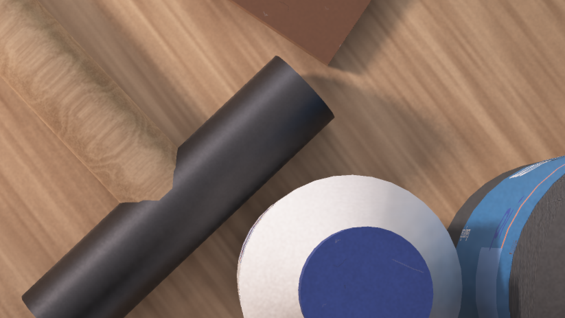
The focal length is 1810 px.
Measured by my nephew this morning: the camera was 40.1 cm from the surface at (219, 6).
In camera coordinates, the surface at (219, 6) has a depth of 40.1 cm.
